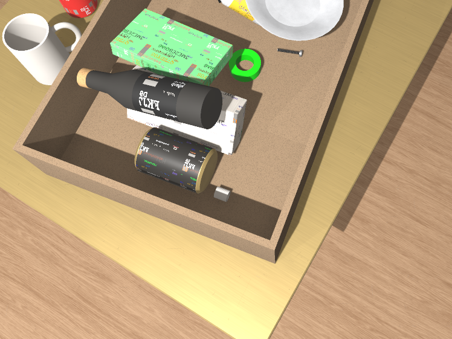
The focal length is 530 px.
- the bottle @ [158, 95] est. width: 6 cm
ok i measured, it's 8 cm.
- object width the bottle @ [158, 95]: 8 cm
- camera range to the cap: 116 cm
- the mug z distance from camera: 119 cm
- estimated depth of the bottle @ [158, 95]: 104 cm
